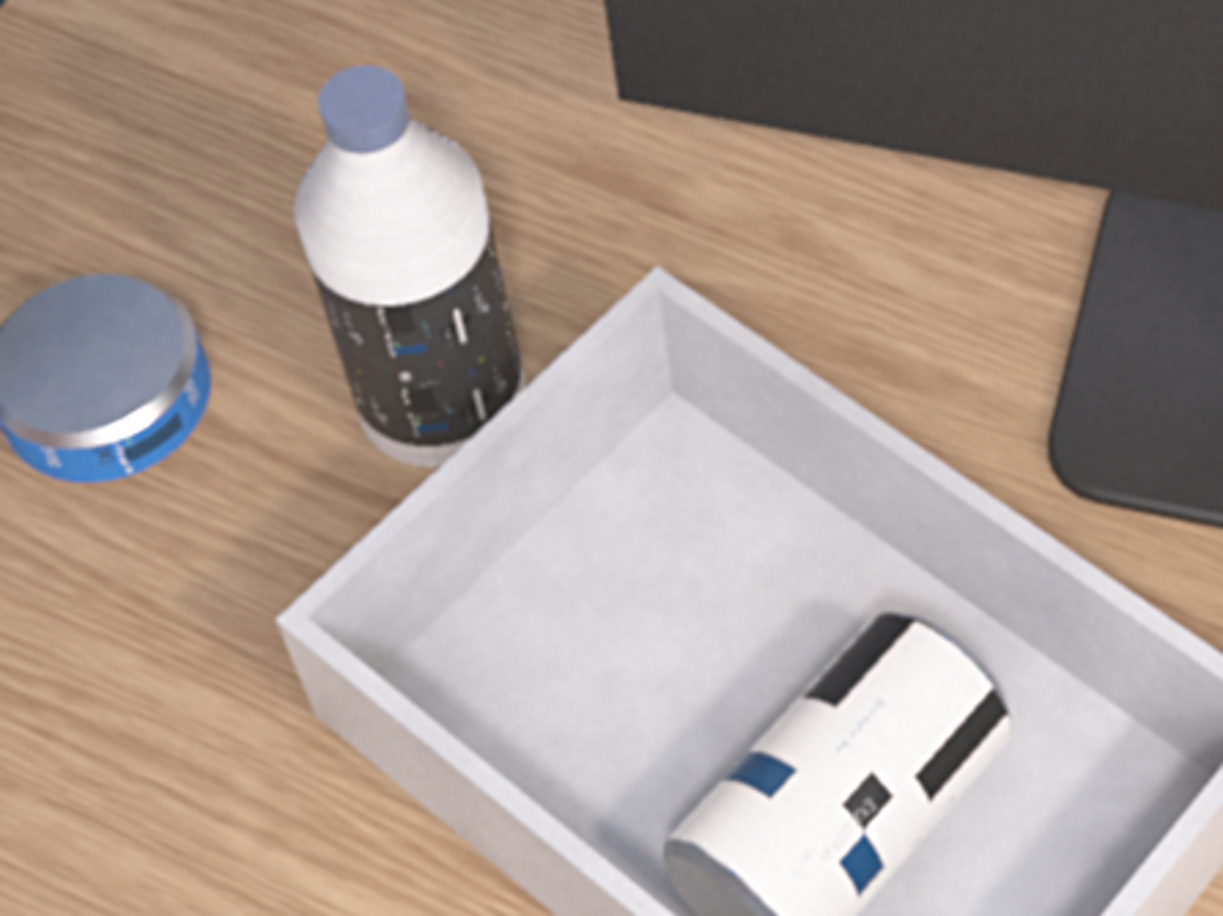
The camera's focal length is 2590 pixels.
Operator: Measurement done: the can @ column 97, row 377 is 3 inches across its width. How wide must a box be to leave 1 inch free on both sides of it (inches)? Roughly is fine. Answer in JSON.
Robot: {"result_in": 5}
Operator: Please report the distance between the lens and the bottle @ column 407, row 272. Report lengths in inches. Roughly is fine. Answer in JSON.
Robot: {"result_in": 34}
